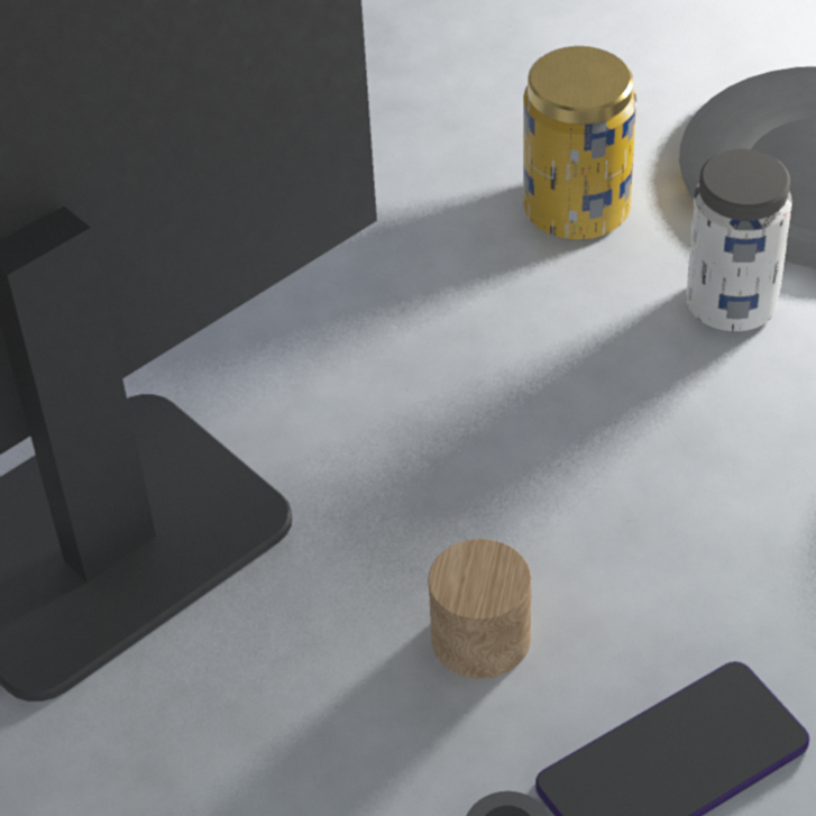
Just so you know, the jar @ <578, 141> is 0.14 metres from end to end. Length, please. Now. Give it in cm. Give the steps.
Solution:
Real size: about 14.0 cm, as given
No estimate is needed, so the answer is 14.0 cm.
